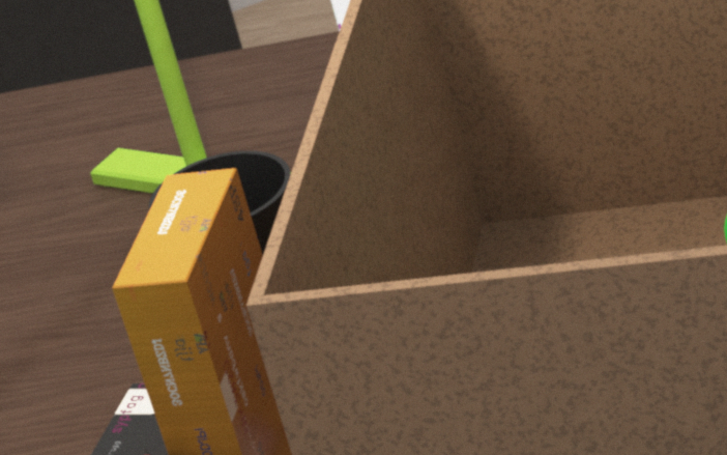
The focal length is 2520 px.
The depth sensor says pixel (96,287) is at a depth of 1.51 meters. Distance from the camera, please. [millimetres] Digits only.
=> 1510
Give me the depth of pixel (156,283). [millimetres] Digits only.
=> 1168
